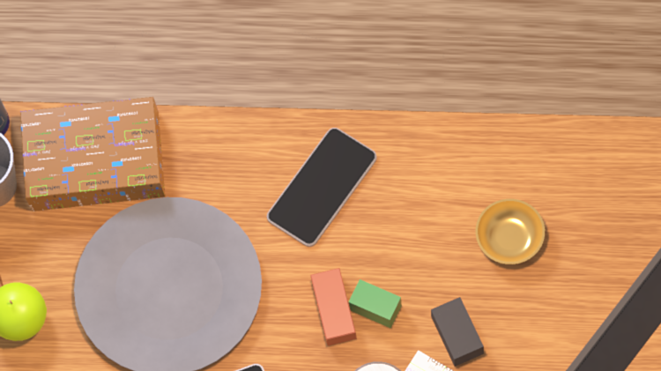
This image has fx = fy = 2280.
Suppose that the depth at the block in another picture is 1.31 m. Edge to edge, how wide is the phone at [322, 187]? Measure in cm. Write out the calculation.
Distance from the camera: about 298.9 cm
Edges: (299, 170), (345, 203)
Span in pixels = sqrt((345 - 299)^2 + (203 - 170)^2) = 57 px
Real span = distance from the camera * span in pixels / focal length = 298.9 * 57 / 2280 = 7.5 cm
